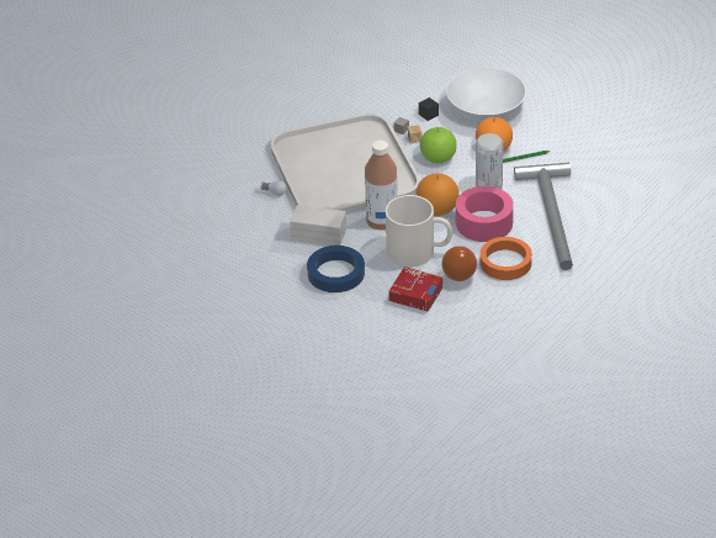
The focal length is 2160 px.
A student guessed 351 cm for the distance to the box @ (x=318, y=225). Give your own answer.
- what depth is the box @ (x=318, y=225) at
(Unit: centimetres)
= 413
